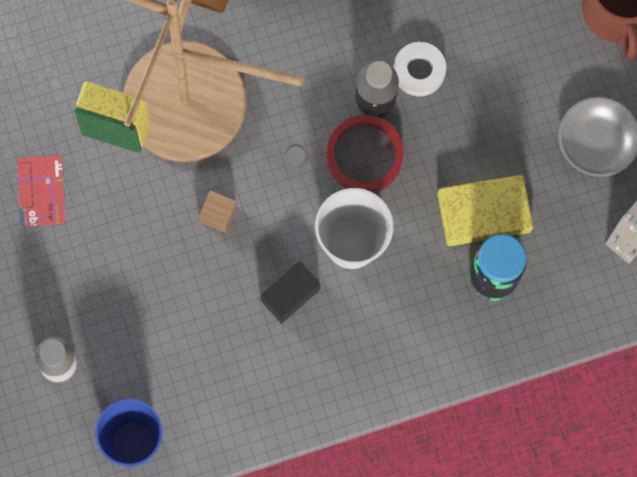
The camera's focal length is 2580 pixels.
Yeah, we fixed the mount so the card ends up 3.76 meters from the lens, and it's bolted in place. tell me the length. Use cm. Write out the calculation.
Depth ≈ 376.0 cm, as given
Endpoints: (39, 157), (42, 224)
Size in pixels = √((42 − 39)² + (224 − 157)²) = 67 px
Physical size = depth × size in pixels / focal length = 376.0 × 67 / 2580 = 9.8 cm
